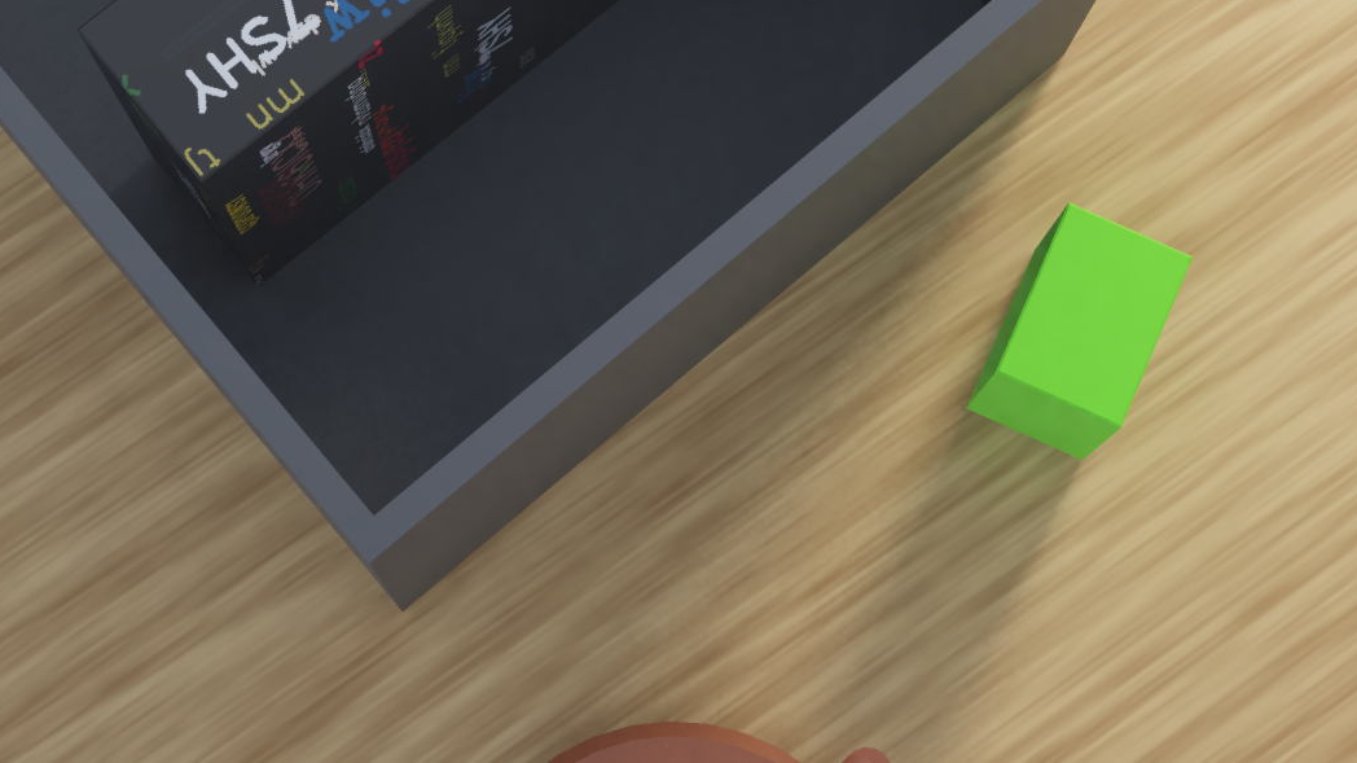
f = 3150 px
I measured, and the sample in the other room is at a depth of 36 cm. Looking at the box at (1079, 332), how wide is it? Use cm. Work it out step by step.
Distance ≈ 101.1 cm
Edges: (1011, 303), (1148, 362)
Apparent span = sqrt((1148 - 1011)^2 + (362 - 303)^2) = 149 px
Real span = distance * apparent span / focal length = 101.1 * 149 / 3150 = 4.8 cm
